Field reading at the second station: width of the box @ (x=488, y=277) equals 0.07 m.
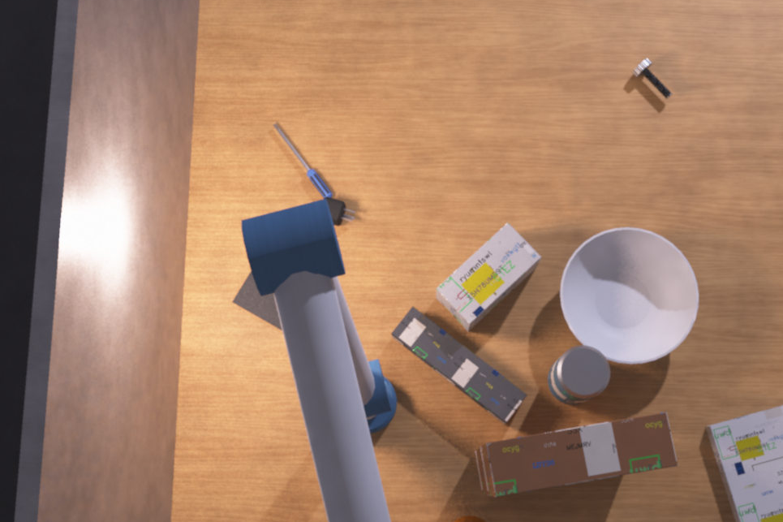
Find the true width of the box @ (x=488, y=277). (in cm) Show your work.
True size = 7.0 cm (as stated)
Answer: 7.0 cm
